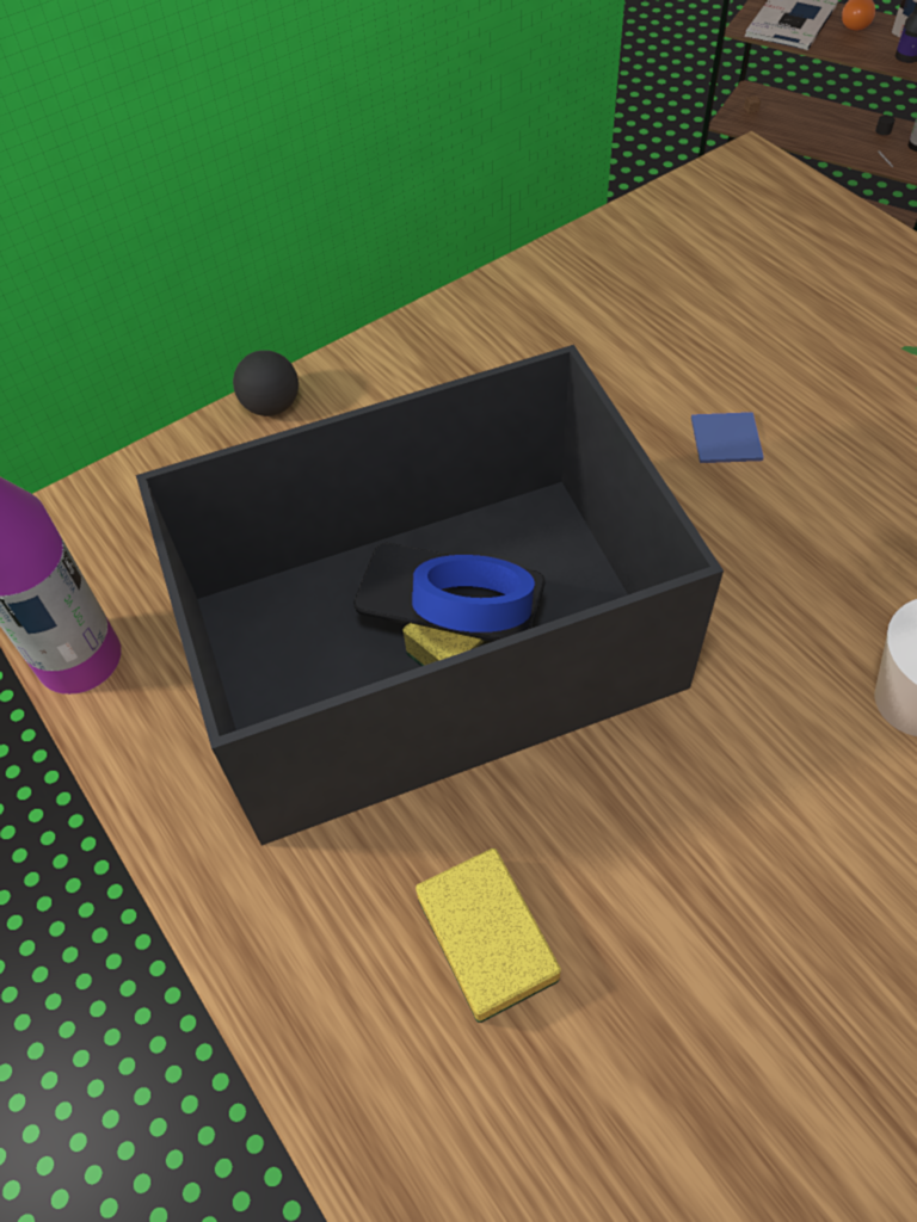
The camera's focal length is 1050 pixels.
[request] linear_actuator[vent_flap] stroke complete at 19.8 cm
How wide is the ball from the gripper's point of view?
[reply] about 6.4 cm
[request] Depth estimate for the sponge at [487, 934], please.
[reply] about 76.2 cm
